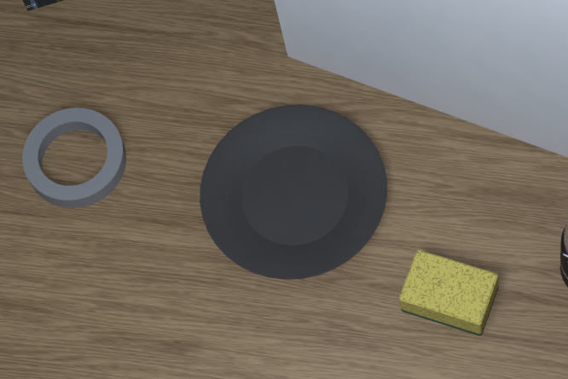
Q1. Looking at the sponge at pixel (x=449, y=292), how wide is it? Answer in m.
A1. 0.07 metres

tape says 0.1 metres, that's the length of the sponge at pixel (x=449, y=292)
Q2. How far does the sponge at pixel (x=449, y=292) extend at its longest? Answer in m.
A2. 0.1 metres

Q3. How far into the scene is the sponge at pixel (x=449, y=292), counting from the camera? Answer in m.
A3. 2.42 metres

